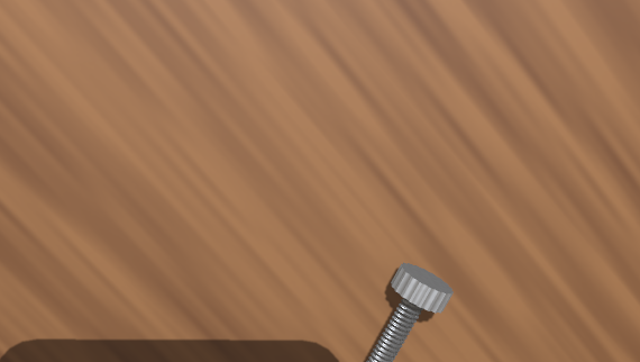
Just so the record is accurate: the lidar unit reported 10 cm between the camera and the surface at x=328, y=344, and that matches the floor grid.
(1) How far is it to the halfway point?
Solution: 5 cm
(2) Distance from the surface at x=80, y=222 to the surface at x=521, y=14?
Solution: 5.6 cm
